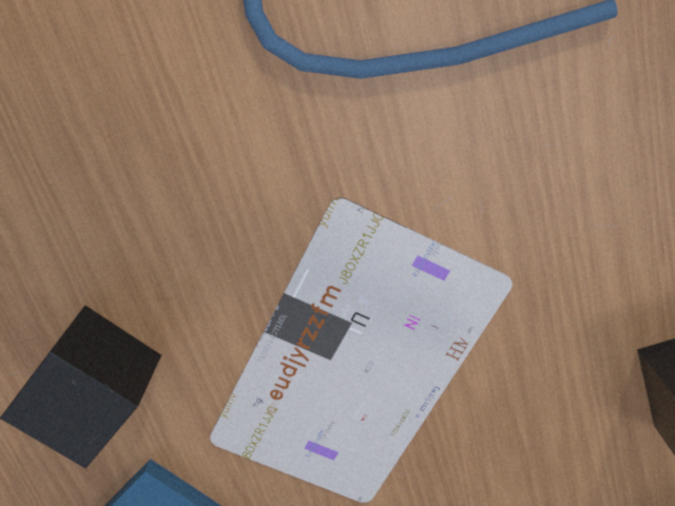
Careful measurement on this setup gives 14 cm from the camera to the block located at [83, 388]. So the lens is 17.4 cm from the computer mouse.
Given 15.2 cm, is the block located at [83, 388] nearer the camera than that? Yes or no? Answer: yes
